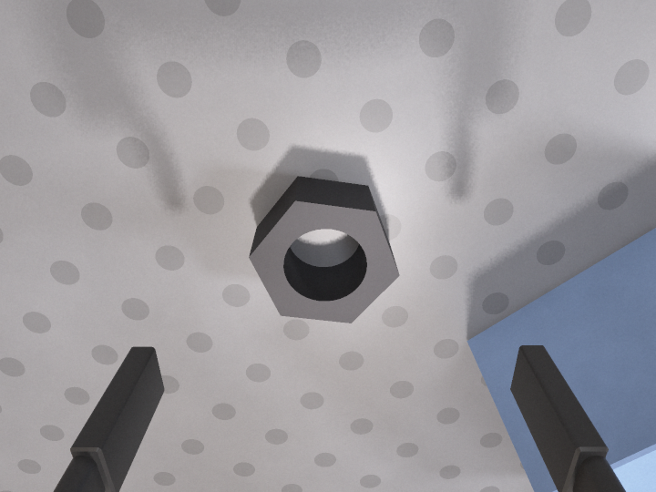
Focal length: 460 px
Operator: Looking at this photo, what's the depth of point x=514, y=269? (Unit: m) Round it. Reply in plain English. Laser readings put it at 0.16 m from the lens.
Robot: Based on your figure, 0.16 m.
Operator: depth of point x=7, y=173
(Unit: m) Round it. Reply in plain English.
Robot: 0.14 m from the camera.
